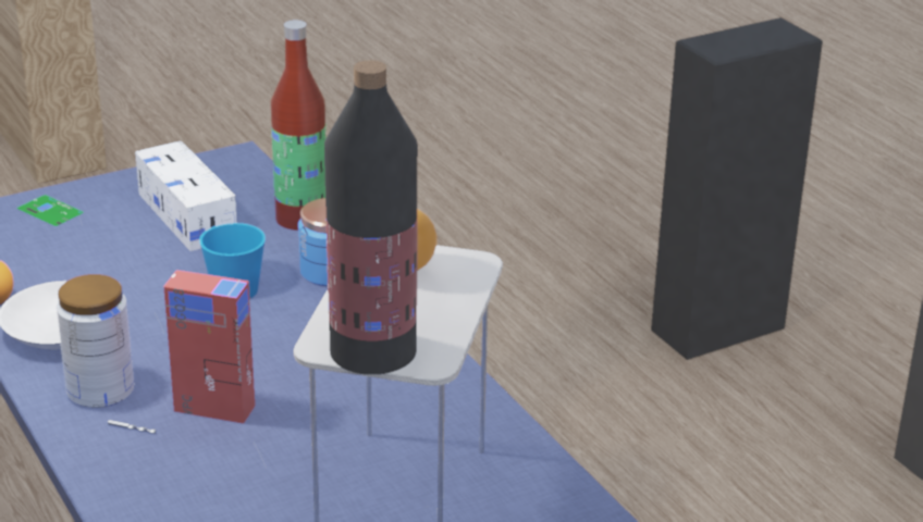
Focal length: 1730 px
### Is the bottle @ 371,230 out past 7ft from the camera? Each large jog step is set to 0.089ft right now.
nope

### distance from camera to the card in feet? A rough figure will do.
around 8ft

